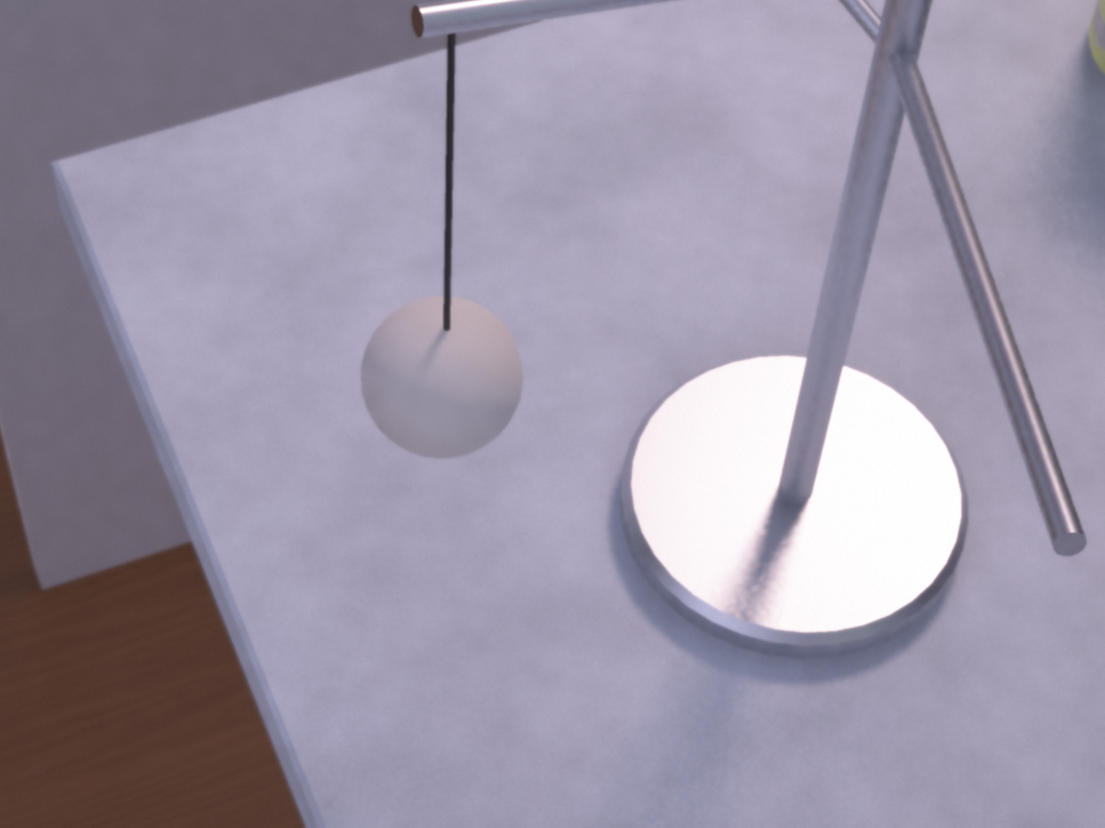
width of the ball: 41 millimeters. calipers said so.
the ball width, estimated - 41 millimeters.
